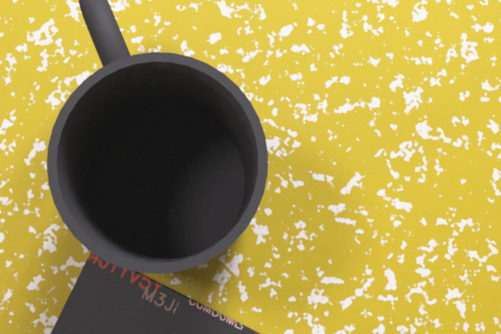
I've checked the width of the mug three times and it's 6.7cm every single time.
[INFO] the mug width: 6.7cm
